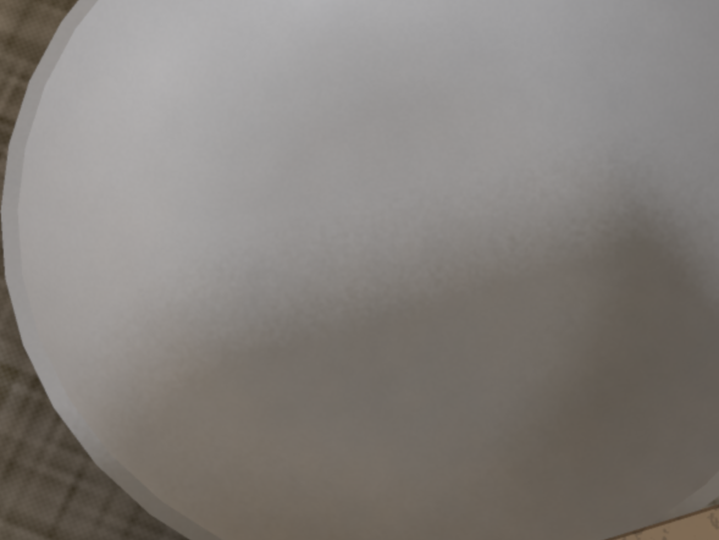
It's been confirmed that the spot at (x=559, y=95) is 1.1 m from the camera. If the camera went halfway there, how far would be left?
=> 0.55 m
